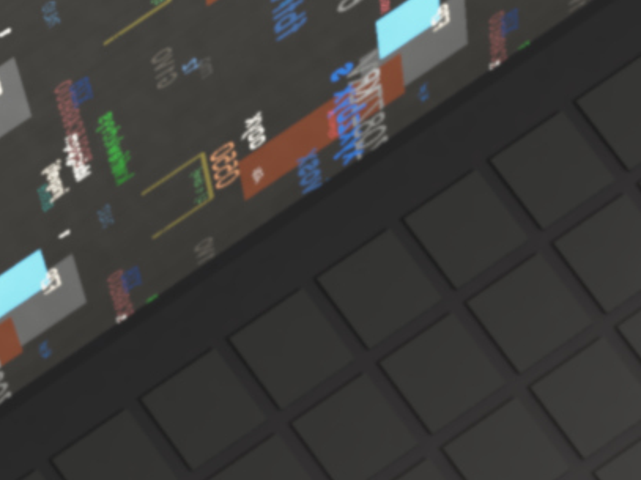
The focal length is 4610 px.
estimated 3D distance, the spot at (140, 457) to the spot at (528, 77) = 4 inches
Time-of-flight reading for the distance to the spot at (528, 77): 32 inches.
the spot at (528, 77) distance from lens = 32 inches
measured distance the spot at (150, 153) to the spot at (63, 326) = 2 inches
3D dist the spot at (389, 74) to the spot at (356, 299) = 2 inches
